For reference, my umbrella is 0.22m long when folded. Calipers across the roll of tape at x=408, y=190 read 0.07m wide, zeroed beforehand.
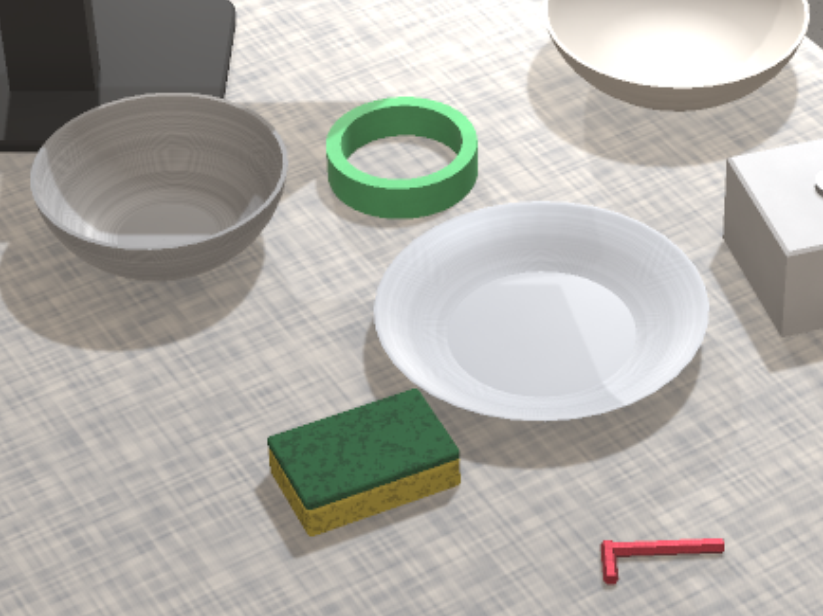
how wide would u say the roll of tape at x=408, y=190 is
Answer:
0.07m.
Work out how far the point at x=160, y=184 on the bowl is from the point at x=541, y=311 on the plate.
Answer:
0.2m.
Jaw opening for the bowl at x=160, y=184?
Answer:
0.11m.
